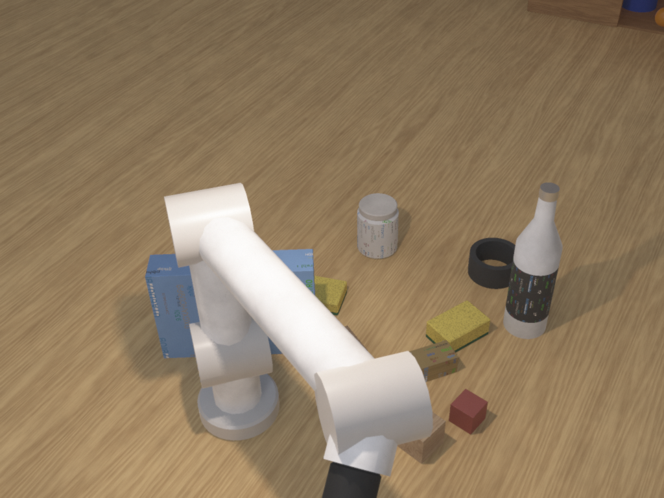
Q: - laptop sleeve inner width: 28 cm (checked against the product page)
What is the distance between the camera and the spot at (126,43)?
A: Looks like 238.7 cm.
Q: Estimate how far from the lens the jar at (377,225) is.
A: 151.6 cm, roughly.
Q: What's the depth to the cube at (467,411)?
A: The depth is 122.3 cm.
